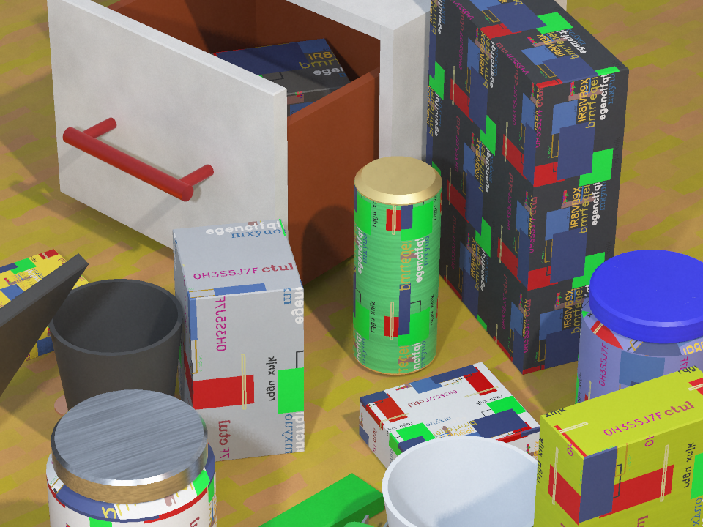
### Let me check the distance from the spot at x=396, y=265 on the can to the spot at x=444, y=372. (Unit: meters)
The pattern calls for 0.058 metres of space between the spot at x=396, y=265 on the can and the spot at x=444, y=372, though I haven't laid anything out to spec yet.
0.072

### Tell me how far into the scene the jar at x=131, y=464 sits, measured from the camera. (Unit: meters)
1.176

